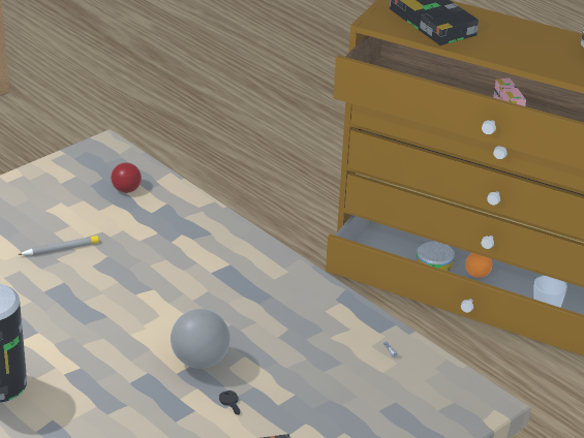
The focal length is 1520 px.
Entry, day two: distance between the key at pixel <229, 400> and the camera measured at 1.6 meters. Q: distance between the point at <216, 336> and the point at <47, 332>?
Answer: 0.21 meters
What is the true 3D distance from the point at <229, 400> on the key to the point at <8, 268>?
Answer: 0.35 meters
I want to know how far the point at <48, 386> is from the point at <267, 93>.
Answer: 2.34 meters
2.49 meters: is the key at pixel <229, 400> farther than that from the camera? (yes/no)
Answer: No
